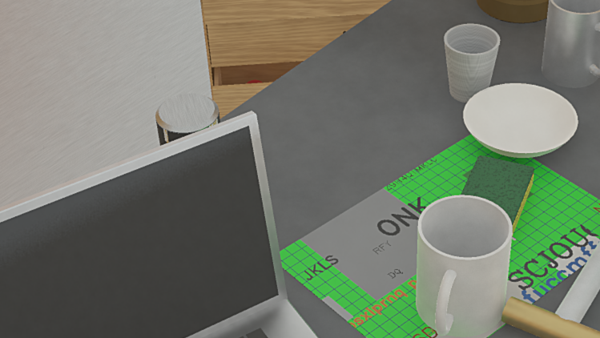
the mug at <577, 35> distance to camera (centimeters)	134.7
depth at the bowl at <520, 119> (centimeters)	134.5
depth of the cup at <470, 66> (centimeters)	133.9
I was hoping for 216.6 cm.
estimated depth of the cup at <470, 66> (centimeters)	133.9
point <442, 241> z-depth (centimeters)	112.9
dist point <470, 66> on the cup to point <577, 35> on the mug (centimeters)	13.6
